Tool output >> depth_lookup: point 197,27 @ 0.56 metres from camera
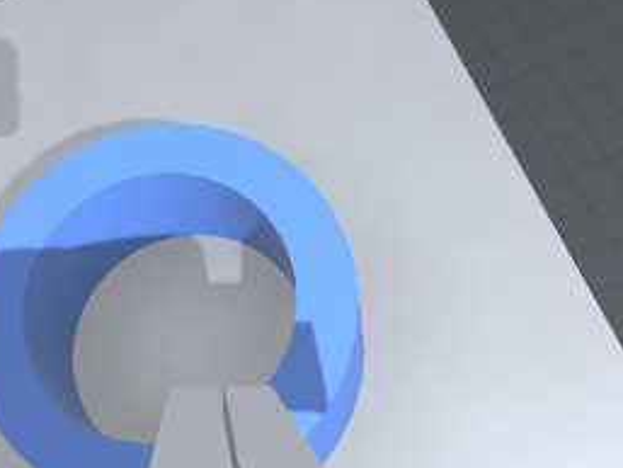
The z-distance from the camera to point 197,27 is 0.56 metres.
